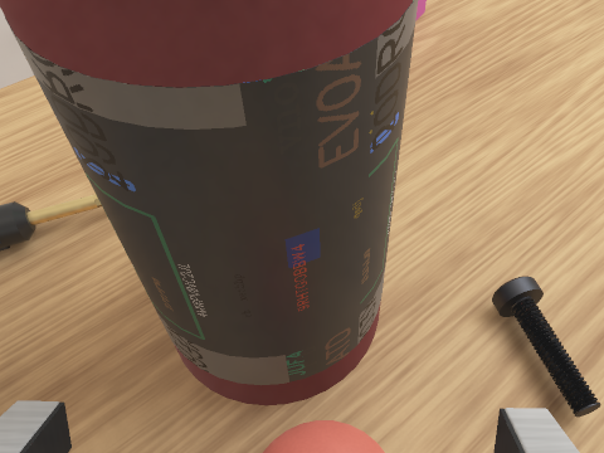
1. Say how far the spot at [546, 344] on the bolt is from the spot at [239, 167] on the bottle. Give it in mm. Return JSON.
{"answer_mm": 117}
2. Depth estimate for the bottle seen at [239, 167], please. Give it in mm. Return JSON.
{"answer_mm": 82}
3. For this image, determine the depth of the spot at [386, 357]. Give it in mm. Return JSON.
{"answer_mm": 164}
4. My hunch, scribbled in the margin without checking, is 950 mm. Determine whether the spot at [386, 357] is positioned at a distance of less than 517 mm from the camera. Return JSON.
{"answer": true}
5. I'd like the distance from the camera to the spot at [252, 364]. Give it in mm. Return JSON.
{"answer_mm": 135}
